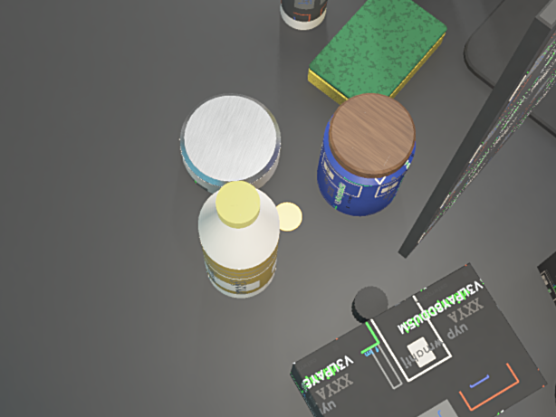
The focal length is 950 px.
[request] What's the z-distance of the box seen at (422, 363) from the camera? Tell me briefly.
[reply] Close to 71.7cm.
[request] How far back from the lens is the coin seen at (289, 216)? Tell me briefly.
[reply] Roughly 81.7cm from the viewpoint.
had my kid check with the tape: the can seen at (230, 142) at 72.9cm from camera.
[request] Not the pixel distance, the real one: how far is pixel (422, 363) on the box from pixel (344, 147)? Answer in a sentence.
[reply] I get 15.7cm.
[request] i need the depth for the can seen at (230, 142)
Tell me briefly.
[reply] 72.9cm, going by the figure you gave.
